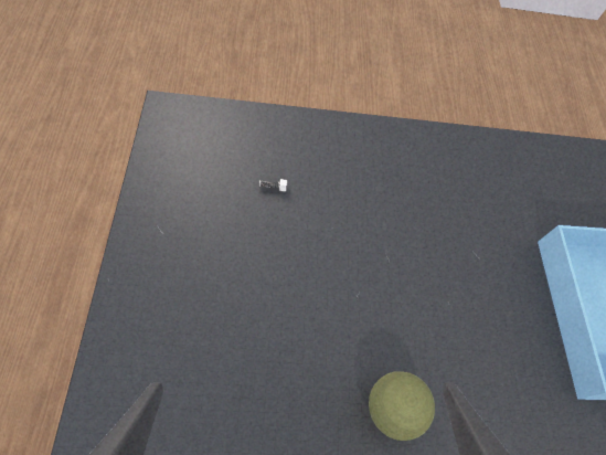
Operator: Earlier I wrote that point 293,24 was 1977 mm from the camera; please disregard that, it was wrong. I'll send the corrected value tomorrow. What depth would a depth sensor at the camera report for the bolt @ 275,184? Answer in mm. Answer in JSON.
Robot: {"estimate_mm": 510}
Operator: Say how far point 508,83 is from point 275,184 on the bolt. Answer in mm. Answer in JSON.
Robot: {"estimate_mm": 1480}
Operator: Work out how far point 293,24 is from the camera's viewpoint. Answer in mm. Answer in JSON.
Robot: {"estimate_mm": 1690}
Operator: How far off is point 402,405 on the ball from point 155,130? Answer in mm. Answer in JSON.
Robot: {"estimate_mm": 404}
